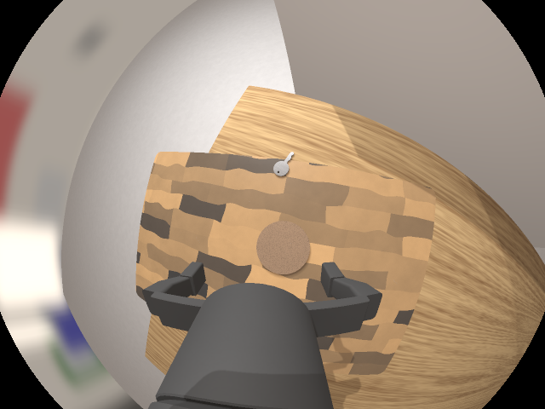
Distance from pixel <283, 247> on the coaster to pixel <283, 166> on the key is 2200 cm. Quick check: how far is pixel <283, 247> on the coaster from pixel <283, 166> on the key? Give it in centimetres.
It looks closer to 13.6 cm, so I'd double-check that 2200 cm.

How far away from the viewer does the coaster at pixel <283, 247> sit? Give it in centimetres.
The camera is 29 cm from the coaster at pixel <283, 247>.

